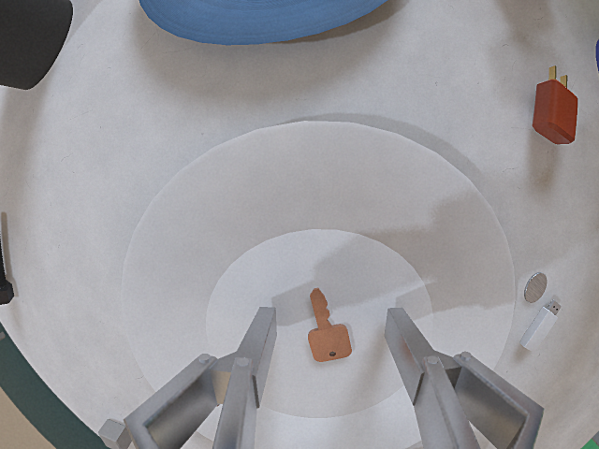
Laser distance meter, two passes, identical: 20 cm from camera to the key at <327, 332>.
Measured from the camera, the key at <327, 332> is 20 cm away.
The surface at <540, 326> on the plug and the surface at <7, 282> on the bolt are 65 cm apart.
